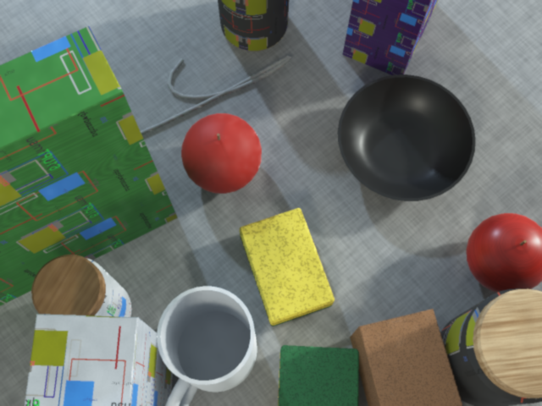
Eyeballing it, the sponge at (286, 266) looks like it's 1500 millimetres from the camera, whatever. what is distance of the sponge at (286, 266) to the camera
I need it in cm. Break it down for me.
Real size ≈ 6.4 cm
Opposite edges: (254, 277), (318, 255)
Size in pixels = √((318 - 254)² + (277 - 255)²) = 68 px
Focal length ≈ 700 px
Depth = focal length · real size / size in pixels = 700 · 6.4 / 68 = 65.9 cm
